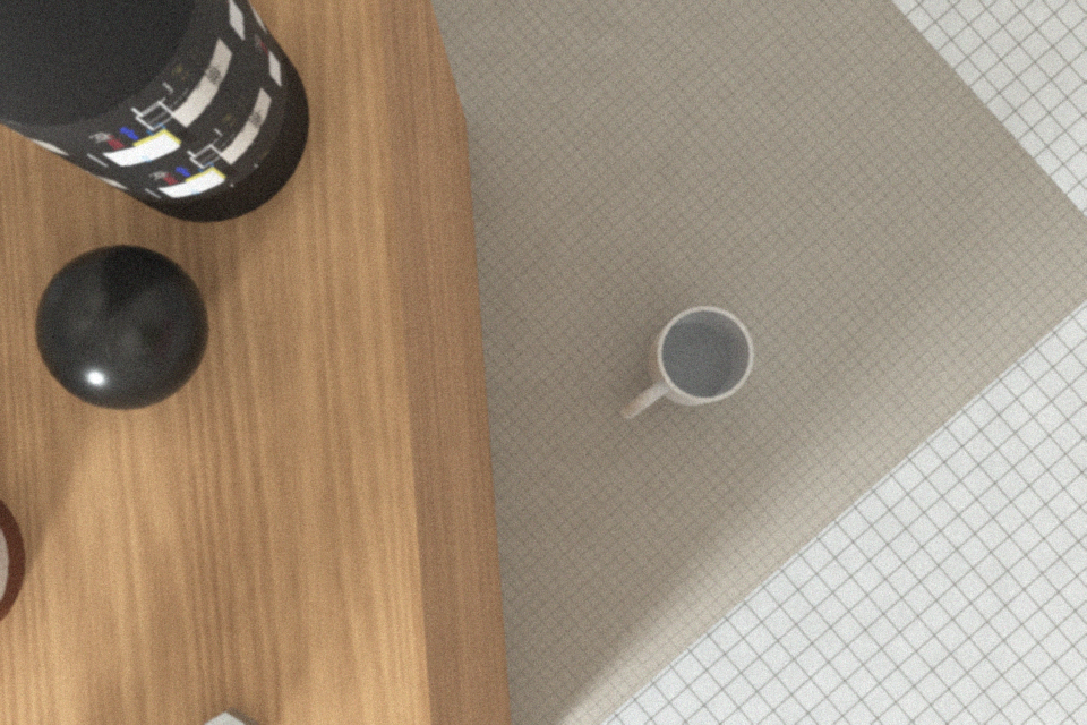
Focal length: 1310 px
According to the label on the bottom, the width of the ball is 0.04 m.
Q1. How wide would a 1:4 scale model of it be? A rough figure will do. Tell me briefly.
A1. That would be 0.01 m.

